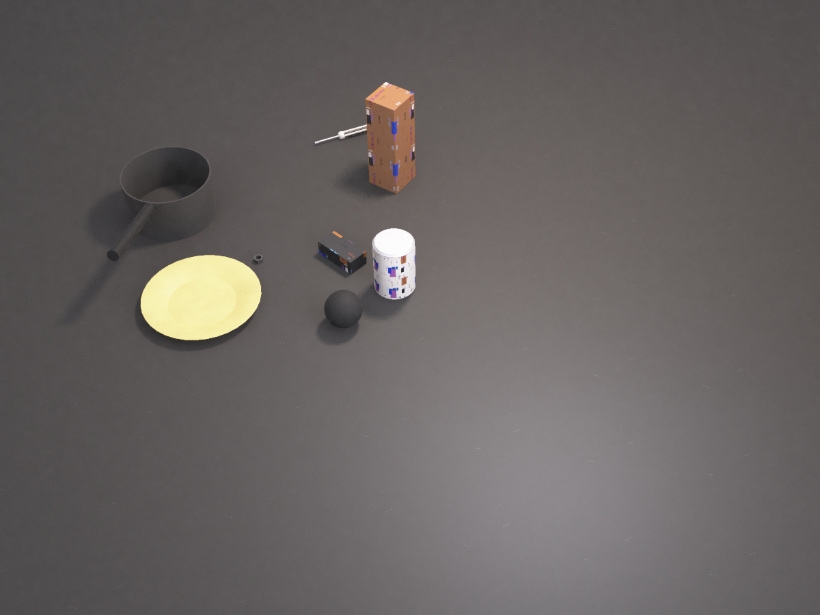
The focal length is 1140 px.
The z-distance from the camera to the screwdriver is 2.3 m.
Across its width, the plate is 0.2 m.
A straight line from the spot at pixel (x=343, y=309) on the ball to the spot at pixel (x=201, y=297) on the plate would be 0.3 m long.
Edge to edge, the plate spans 0.2 m.
